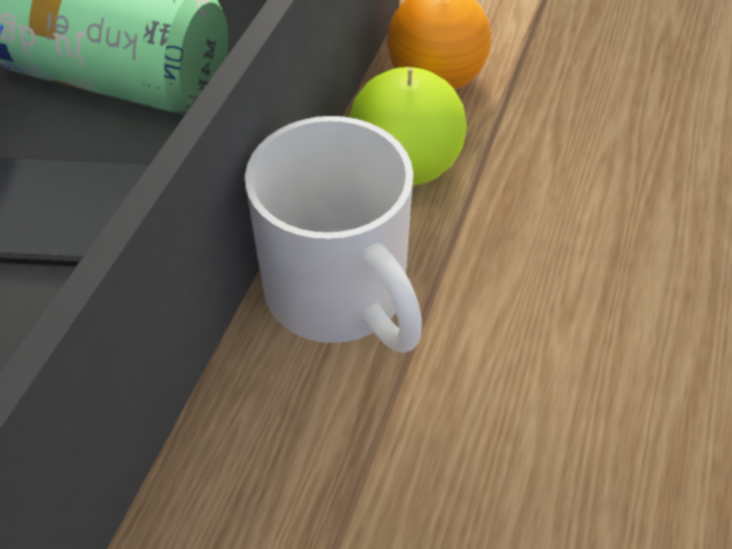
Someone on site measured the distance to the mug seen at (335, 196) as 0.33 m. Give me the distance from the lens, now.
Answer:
0.33 m
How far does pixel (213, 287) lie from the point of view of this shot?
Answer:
roughly 0.293 m
